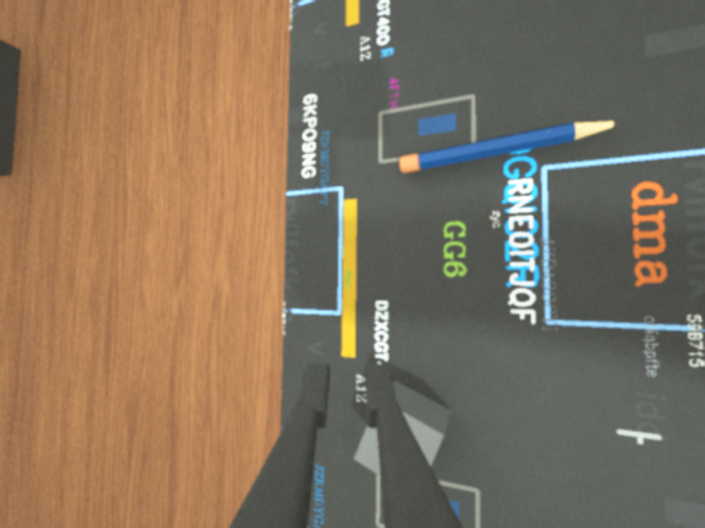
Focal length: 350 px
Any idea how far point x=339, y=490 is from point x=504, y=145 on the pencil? A straight line from point x=504, y=145 on the pencil to point x=339, y=490 would be 24.6 centimetres long.
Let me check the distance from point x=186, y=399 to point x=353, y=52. The straight-line distance between point x=186, y=399 and point x=353, y=52 is 123 centimetres.
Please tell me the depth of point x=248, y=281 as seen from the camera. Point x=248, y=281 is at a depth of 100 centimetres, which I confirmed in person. The camera is separated from point x=248, y=281 by 100 centimetres.
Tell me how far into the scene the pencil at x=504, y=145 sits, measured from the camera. The pencil at x=504, y=145 sits 18.3 centimetres from the camera.
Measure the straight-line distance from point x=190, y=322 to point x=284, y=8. Going straight from point x=190, y=322 to point x=284, y=8 covers 98.1 centimetres.
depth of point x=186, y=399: The z-distance from the camera to point x=186, y=399 is 105.8 centimetres.
